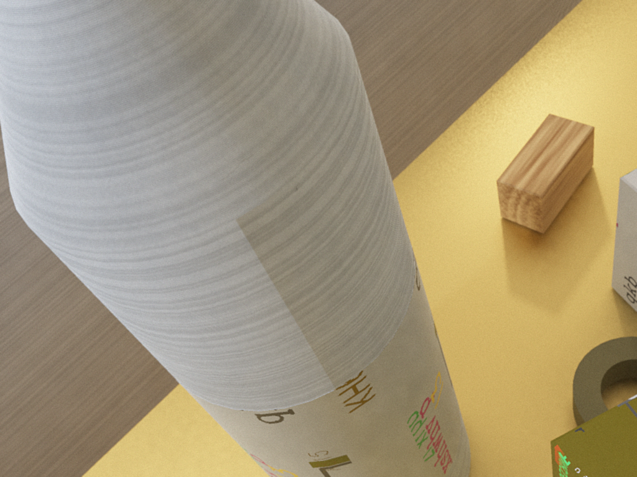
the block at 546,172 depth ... 0.377 m
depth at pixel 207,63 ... 0.129 m
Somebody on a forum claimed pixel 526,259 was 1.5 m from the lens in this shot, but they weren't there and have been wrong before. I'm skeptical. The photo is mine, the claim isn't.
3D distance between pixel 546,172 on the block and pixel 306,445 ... 0.227 m
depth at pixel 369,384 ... 0.204 m
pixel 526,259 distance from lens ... 0.386 m
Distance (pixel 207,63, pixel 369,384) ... 0.112 m
